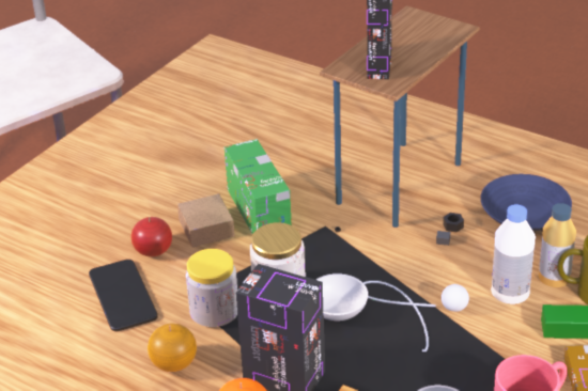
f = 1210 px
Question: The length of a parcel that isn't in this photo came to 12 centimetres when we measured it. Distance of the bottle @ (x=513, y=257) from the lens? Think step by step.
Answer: Physical span ~ 5.9 cm
Edge pixels: (494, 252), (532, 255)
Span in the image = sqrt((532 - 494)**2 + (255 - 252)**2) = 38 px
Distance from the camera = focal length * physical span / span in the image = 1210 * 5.9 / 38 = 187.9 cm
